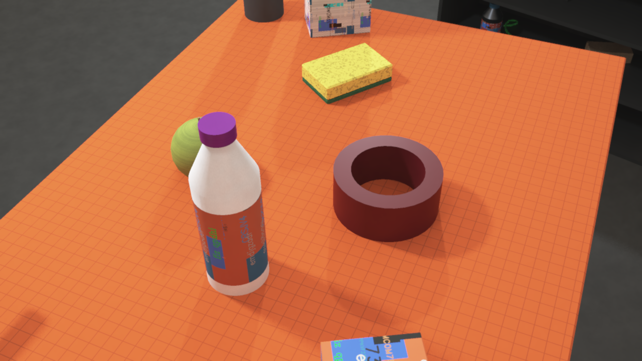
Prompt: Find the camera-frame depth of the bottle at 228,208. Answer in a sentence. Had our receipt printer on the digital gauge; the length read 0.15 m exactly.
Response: Its depth is about 0.557 m.

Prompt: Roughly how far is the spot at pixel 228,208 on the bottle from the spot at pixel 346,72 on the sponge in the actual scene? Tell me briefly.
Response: About 0.36 m, straight-line.

